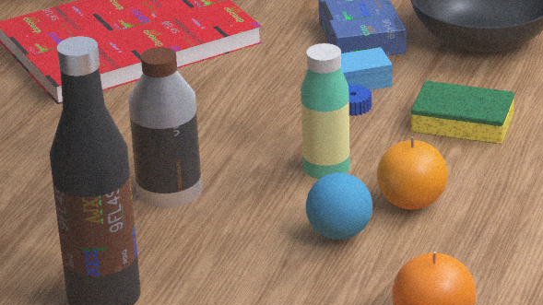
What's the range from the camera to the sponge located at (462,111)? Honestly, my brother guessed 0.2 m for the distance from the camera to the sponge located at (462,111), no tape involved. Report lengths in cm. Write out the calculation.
Actual size: about 9.2 cm
Opposite edges: (413, 105), (511, 118)
Size in the image = sqrt((511 - 413)^2 + (118 - 105)^2) = 99 px
Focal length: about 1730 px
Depth = focal length * actual size / size in the image = 1730 * 9.2 / 99 = 160.8 cm
